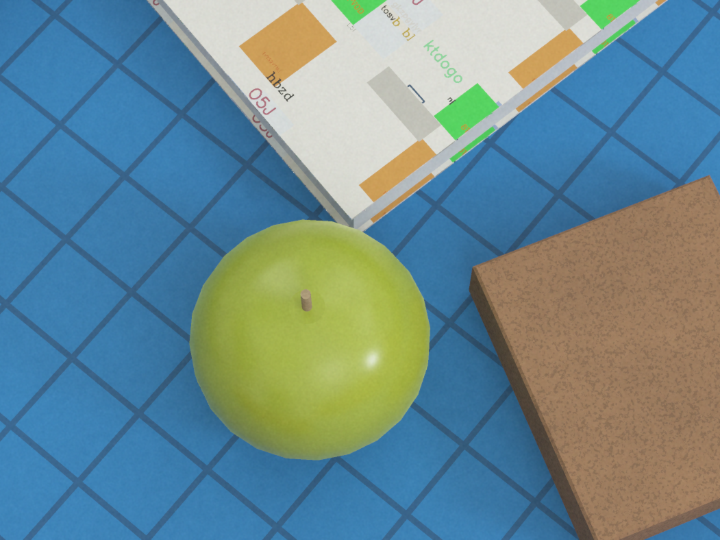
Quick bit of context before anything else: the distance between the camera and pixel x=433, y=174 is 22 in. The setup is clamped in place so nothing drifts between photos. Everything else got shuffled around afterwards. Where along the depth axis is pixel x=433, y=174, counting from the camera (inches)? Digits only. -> 22
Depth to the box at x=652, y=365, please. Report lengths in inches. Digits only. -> 20.4
